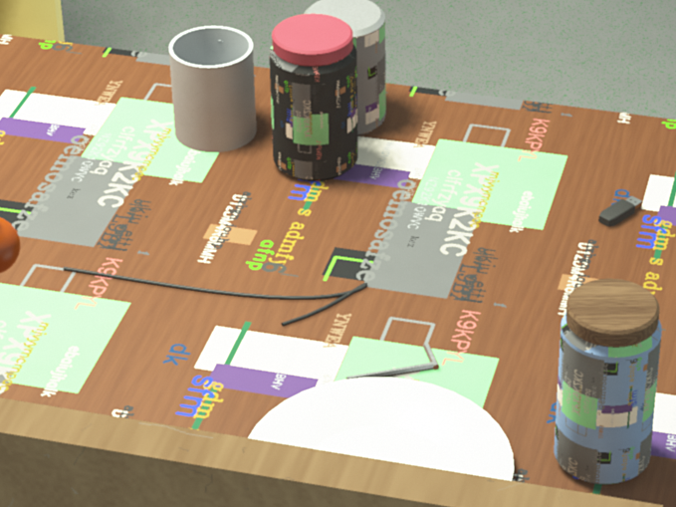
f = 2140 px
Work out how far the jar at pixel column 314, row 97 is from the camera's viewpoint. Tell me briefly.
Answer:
Close to 1.84 meters.
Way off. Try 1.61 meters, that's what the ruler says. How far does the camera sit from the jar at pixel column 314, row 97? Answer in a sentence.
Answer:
I'll go with the given 1.61 meters.
